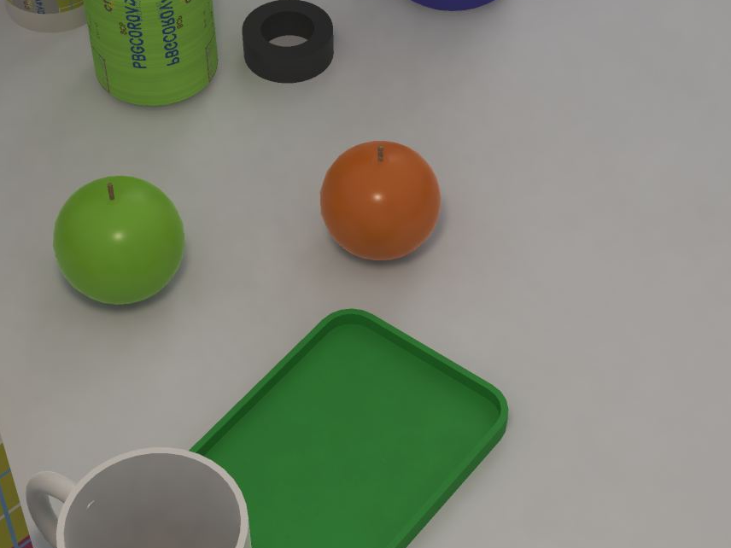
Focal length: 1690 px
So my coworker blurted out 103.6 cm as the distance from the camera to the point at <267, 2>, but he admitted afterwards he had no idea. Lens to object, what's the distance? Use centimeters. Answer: 101.6
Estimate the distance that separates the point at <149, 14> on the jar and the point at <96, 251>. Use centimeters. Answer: 15.7
